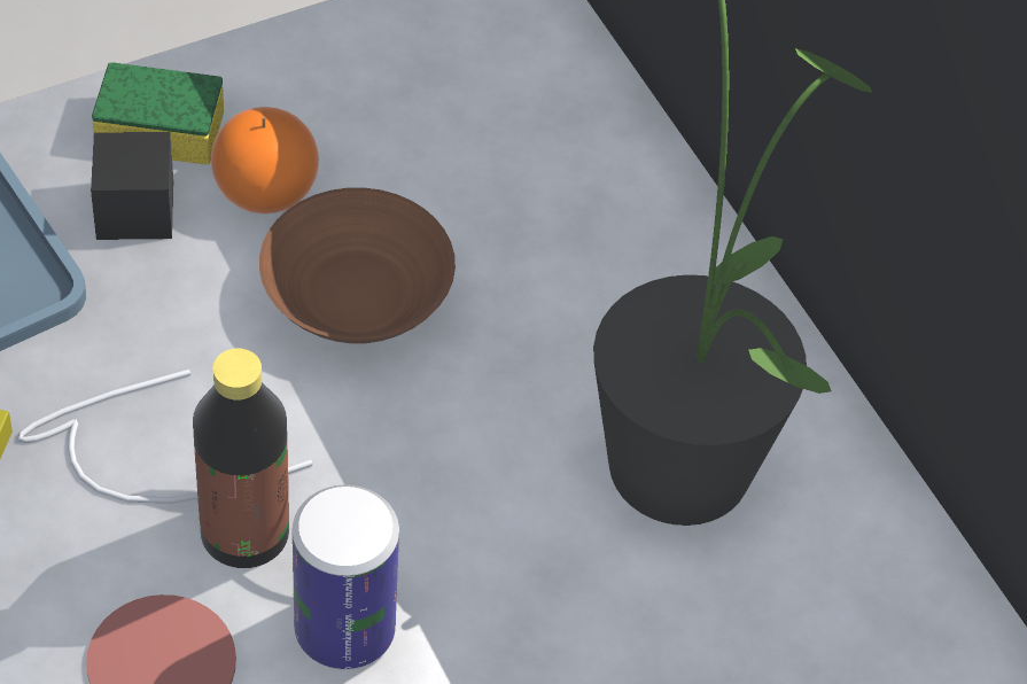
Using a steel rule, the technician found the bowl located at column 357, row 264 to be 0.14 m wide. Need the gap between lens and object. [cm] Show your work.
Actual size = 14.0 cm, as given
Edge pixels: (259, 265), (454, 265)
Size in the image = 454 - 259 = 195 px
Focal length ≈ 2580 px
Distance from the camera = focal length · actual size / size in the image = 2580 · 14.0 / 195 = 185.2 cm
